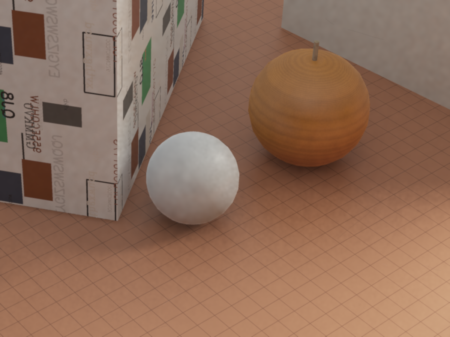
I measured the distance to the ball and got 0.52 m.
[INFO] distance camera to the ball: 0.52 m
